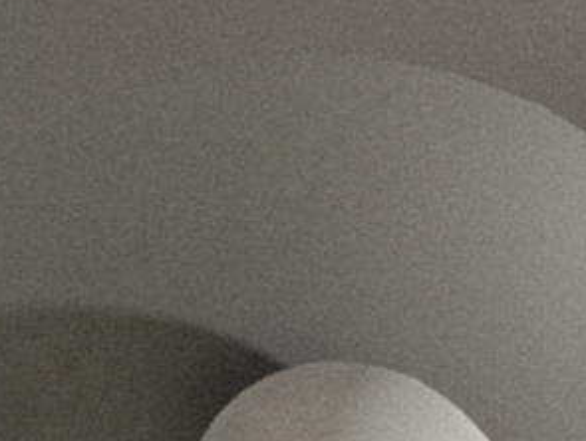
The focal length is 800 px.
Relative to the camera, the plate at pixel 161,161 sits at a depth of 0.11 metres.
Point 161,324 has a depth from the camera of 0.11 metres.
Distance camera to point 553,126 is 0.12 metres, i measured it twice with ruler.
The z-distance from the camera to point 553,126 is 0.12 metres.
